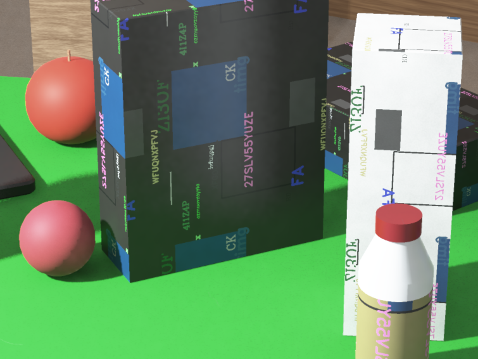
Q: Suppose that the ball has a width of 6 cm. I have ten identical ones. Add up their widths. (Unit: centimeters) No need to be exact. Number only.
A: 60
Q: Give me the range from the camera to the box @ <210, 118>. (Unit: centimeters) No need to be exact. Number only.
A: 123
